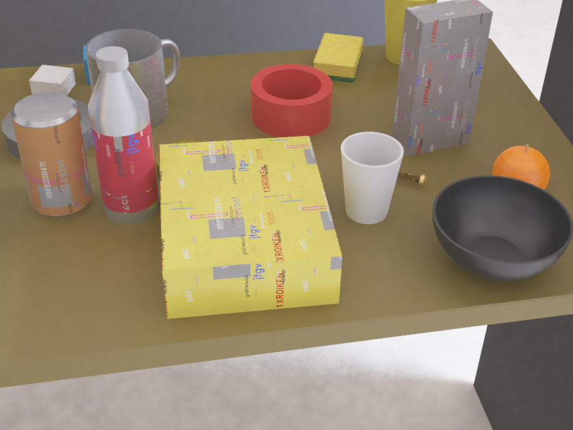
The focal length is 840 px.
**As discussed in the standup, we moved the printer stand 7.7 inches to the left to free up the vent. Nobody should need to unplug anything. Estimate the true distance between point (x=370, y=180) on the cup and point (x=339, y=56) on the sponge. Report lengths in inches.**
~13.5 inches

